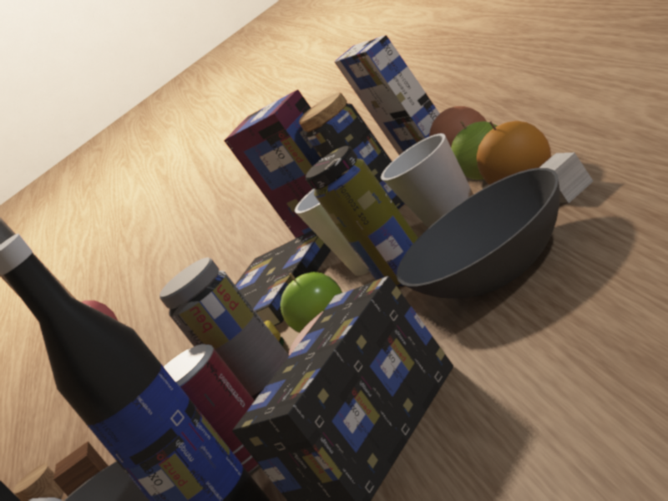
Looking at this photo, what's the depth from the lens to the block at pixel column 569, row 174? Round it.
~125 cm
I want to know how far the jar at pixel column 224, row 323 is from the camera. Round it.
~123 cm
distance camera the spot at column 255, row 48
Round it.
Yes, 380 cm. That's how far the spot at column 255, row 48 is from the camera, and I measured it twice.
380 cm
